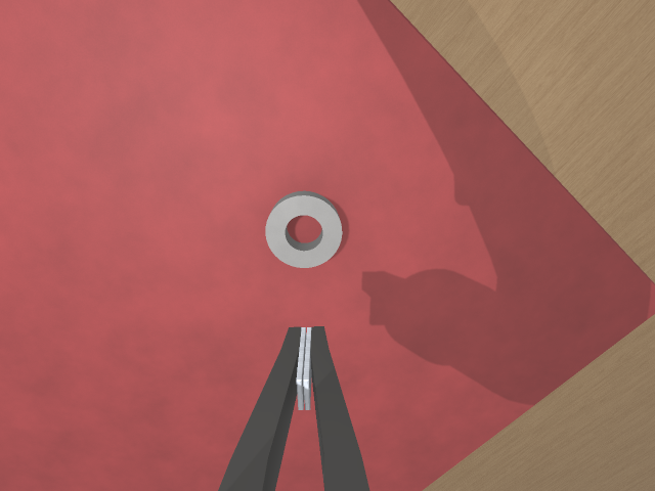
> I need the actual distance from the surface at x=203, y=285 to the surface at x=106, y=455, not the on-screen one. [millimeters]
My estimate is 271 millimetres.
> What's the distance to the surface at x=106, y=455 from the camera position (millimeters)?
Maybe 368 millimetres.
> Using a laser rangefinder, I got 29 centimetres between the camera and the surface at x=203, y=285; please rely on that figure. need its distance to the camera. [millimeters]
Depth: 290 millimetres.
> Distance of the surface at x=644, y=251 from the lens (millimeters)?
The depth is 1270 millimetres.
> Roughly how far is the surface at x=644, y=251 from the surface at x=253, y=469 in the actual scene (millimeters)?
I get 1786 millimetres.
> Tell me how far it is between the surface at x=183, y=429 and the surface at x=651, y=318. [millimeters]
I get 1959 millimetres.
